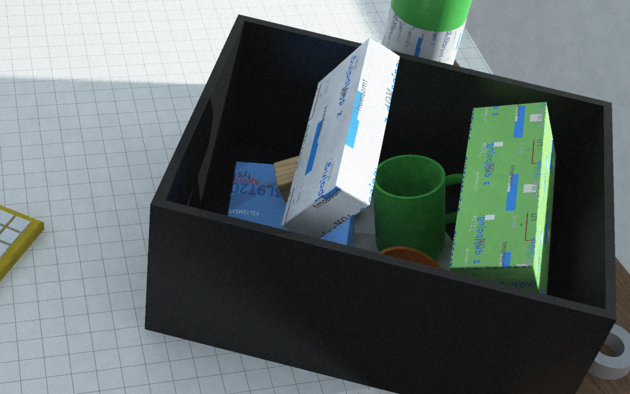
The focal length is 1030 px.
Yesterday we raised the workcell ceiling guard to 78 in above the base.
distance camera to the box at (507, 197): 37 in
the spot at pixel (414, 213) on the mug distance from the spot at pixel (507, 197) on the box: 3.9 in
